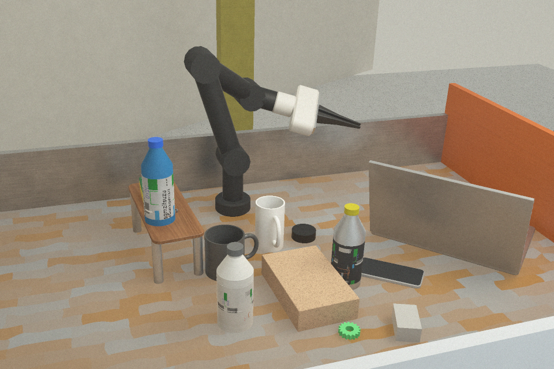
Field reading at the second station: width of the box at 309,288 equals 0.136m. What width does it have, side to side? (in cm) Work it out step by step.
Physical span ≈ 13.6 cm, as given
There's nothing to calculate: the width is 13.6 cm.
